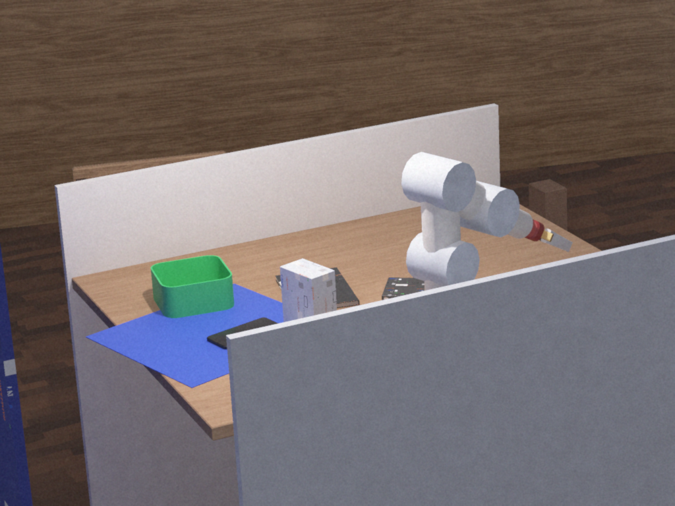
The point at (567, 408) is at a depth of 367 centimetres.
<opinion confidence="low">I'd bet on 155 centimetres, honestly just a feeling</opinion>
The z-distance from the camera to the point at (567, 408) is 367 centimetres.
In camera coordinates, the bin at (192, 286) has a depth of 404 centimetres.
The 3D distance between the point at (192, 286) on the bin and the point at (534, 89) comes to 369 centimetres.
